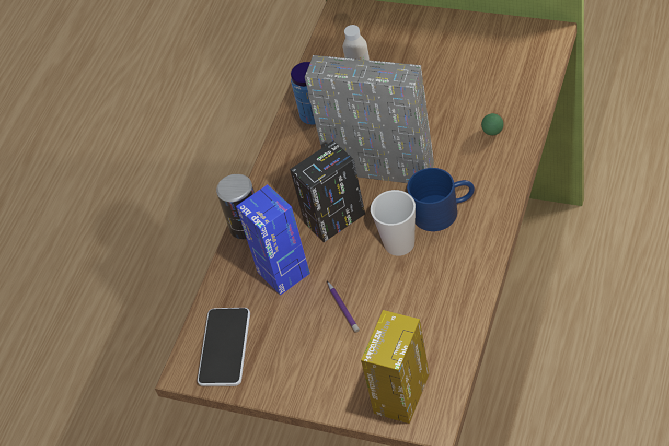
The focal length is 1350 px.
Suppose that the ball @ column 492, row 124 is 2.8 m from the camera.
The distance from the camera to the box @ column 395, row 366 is 2.3 m.
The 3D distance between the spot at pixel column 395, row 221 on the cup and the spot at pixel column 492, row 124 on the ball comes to 0.31 m.
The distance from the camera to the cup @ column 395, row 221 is 2.69 m.
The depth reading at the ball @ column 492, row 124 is 2.8 m.
